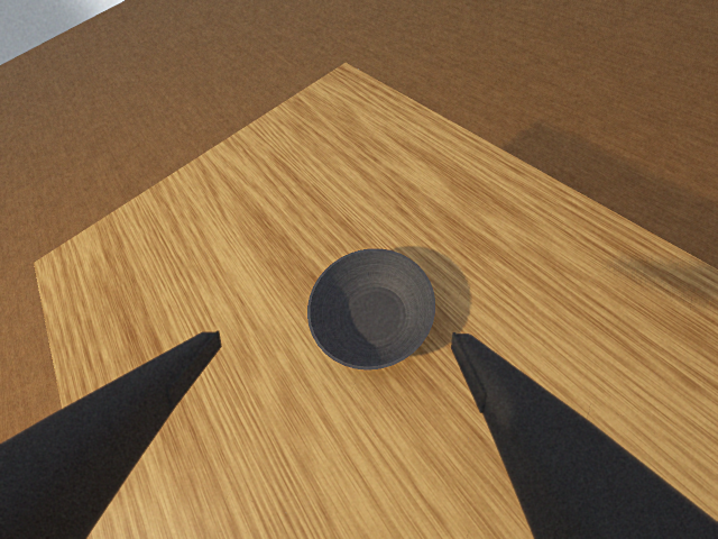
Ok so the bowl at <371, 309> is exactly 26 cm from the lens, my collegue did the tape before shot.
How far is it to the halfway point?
13 cm.

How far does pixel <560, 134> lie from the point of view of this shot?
97.8 cm.

